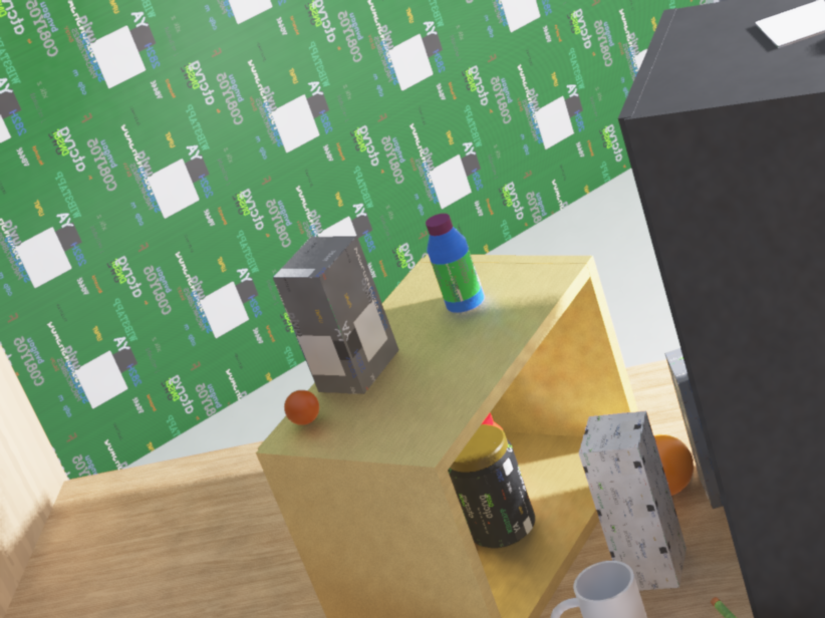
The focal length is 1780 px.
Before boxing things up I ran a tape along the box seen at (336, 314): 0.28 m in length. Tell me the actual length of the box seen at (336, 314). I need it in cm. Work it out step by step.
Physical span ~ 28.0 cm (as stated)
Answer: 28.0 cm
